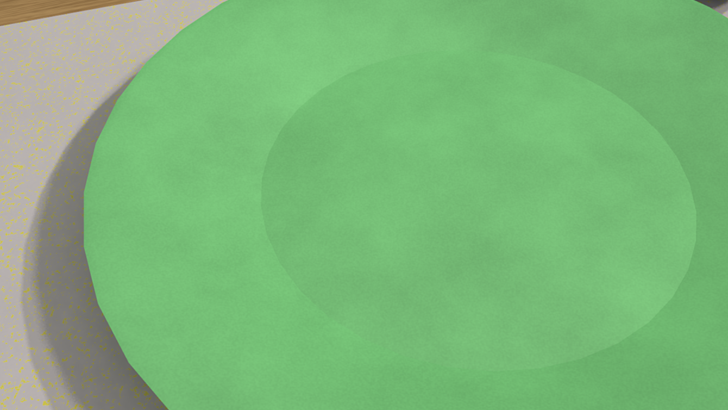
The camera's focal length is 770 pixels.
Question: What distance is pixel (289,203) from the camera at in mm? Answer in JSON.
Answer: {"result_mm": 273}

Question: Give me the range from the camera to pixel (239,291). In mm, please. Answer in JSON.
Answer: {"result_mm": 242}

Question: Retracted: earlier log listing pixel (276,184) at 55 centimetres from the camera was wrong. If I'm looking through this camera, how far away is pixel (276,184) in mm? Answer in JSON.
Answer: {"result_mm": 280}

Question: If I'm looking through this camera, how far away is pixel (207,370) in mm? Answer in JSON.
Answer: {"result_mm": 215}

